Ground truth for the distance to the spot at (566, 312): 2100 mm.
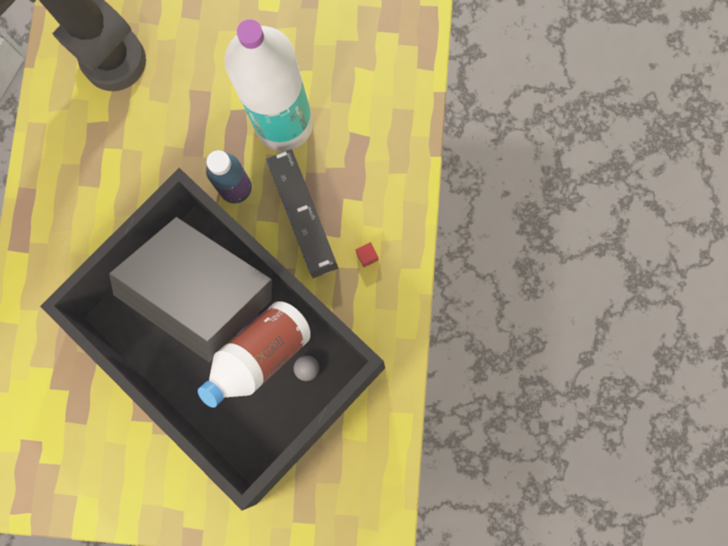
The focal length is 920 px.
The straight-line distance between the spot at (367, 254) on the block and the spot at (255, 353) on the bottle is 254 mm.
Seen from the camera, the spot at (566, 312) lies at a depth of 2100 mm.
